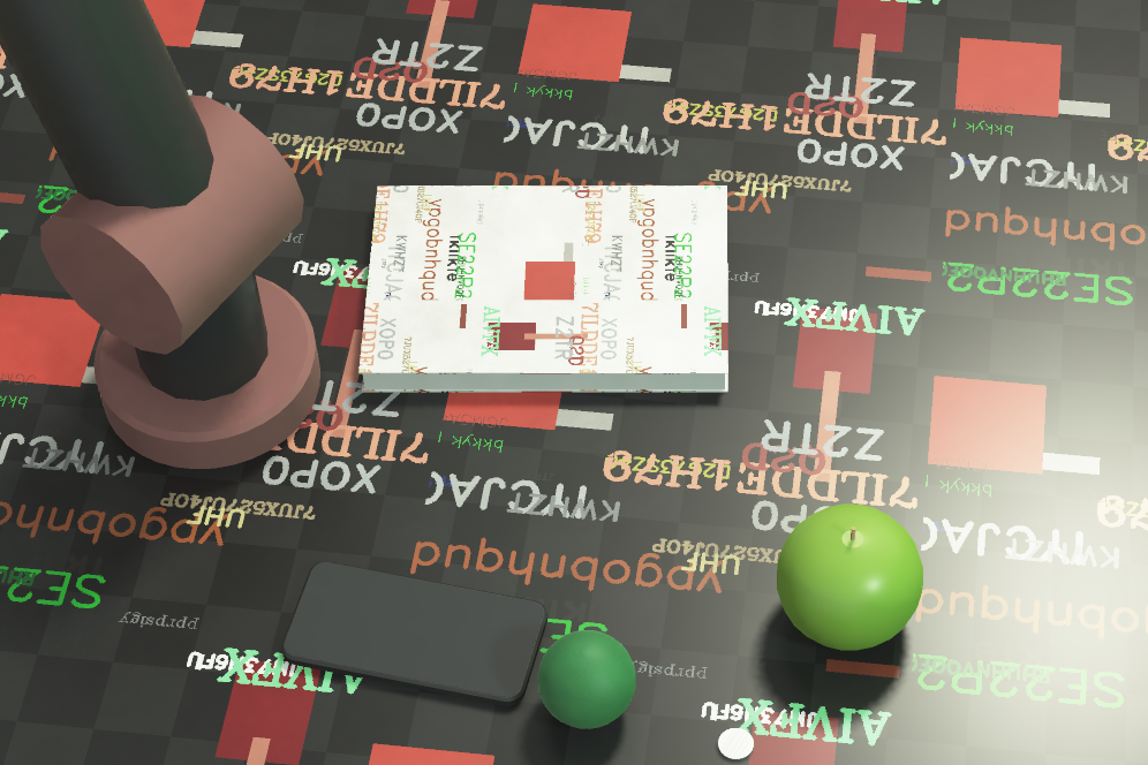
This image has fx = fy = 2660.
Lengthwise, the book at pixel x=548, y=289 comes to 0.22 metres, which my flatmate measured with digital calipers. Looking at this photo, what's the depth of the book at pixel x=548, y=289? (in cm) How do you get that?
Actual size = 22.0 cm (from the question)
Edge pixels: (368, 289), (726, 289)
Apparent size = 726 − 368 = 358 px
Depth = focal length × actual size ÷ apparent size = 2660 × 22.0 ÷ 358 = 163.5 cm
